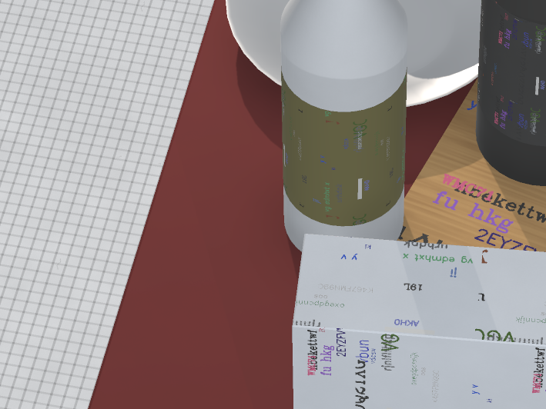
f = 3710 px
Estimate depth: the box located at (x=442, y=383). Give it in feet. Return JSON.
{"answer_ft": 6.7}
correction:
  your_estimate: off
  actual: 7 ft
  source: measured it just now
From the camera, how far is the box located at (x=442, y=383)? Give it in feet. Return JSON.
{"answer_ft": 7}
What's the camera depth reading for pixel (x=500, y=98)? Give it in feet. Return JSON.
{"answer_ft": 7.9}
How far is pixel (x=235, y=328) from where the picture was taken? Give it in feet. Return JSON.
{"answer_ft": 7.9}
